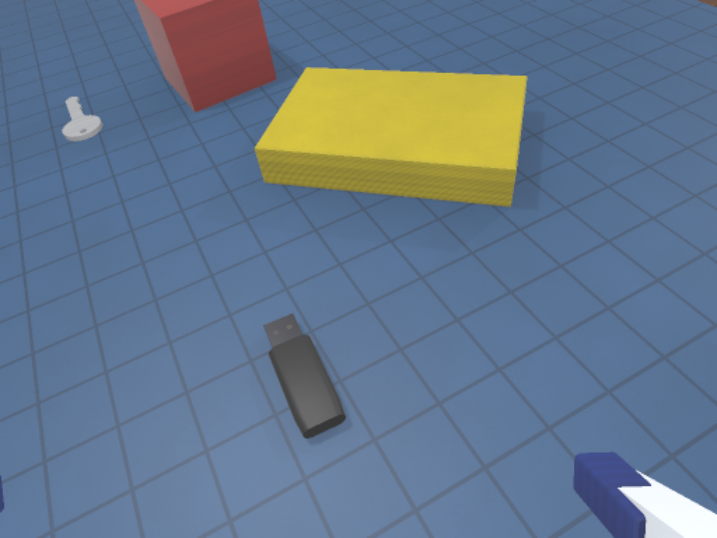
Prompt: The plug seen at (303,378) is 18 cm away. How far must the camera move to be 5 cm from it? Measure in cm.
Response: 13 cm

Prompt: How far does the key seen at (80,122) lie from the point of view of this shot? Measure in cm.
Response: 31.9 cm

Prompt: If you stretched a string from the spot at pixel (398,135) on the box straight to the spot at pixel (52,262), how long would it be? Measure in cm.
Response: 17.2 cm

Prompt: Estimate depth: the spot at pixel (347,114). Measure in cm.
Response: 26 cm

